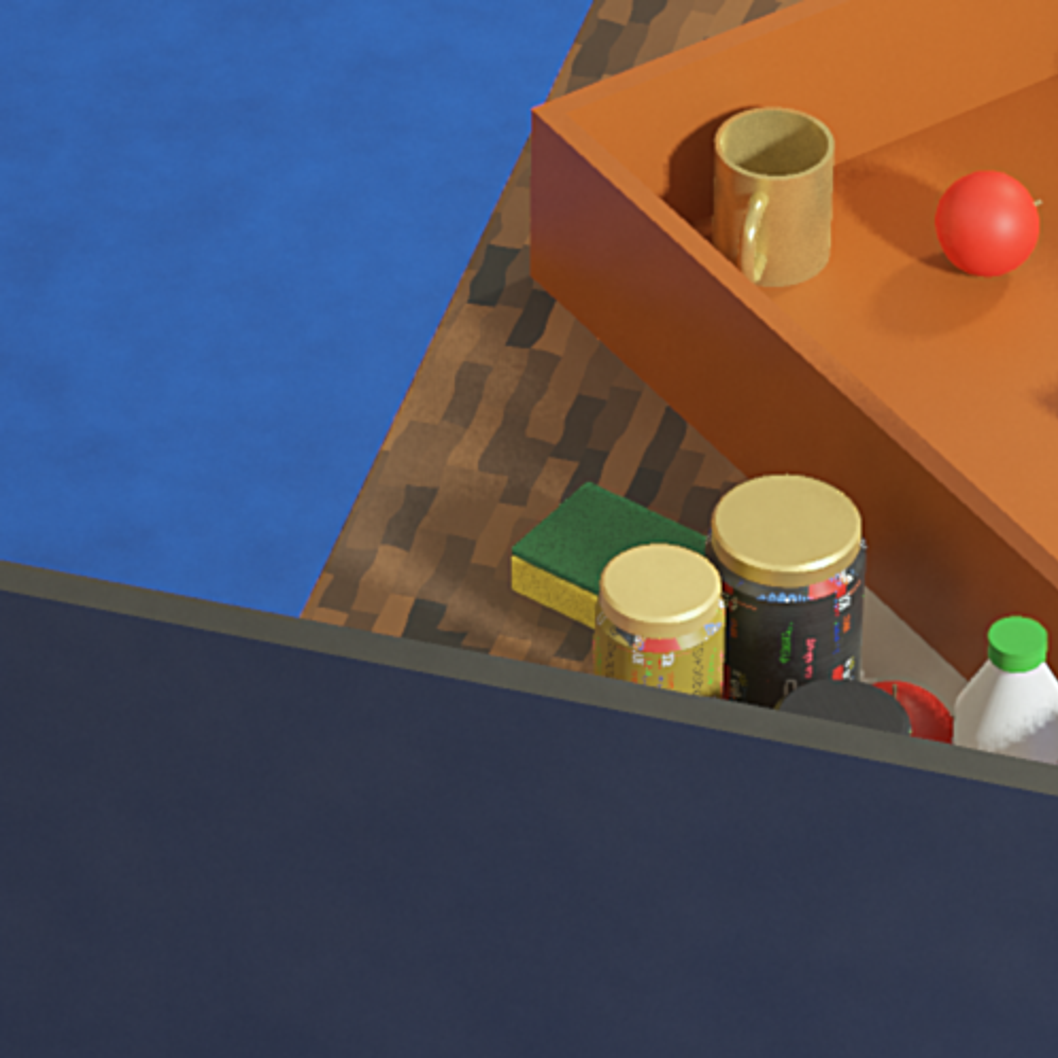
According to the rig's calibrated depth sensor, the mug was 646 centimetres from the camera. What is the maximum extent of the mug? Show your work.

Distance from the camera = 646.0 cm (your figure)
Edge pixels: (770, 286), (775, 109)
Apparent size = √((775 - 770)² + (286 - 109)²) = 177 px
Focal length ≈ 8440 px
True size = distance from the camera × apparent size / focal length = 646.0 × 177 / 8440 = 13.5 cm
